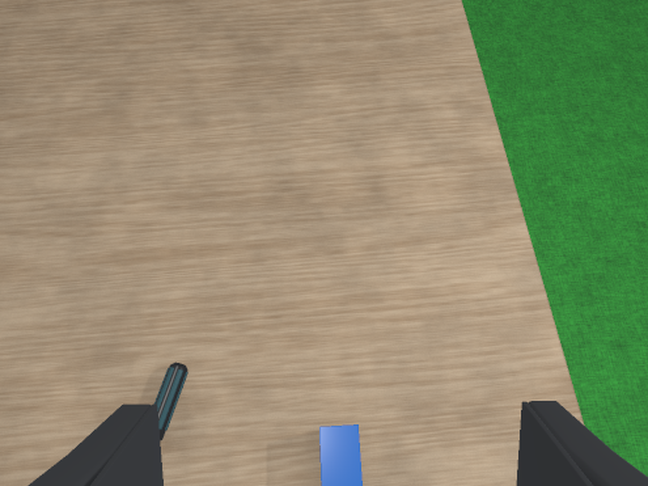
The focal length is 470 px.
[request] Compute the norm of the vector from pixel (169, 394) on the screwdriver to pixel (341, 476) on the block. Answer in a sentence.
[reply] That's roughly 149 millimeters.
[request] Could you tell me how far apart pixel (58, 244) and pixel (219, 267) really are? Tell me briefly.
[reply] Estimated: 159 millimeters.
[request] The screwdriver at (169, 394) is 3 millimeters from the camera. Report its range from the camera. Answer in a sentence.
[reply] It looks closer to 376 millimeters, so I'd double-check that 3 millimeters.
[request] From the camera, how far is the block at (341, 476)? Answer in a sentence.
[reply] That's 328 millimeters.
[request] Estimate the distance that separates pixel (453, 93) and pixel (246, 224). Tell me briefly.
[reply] Around 269 millimeters, point to point.
